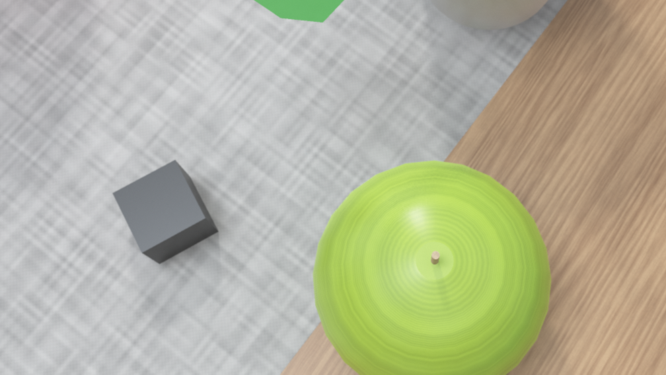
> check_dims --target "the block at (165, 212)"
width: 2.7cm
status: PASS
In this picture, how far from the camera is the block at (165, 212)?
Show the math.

Physical size = 2.7 cm (your figure)
Edges: (130, 231), (199, 194)
Apparent size = √((199 - 130)² + (231 - 194)²) = 78 px
Focal length ≈ 930 px
Depth = focal length · physical size / apparent size = 930 · 2.7 / 78 = 32.2 cm
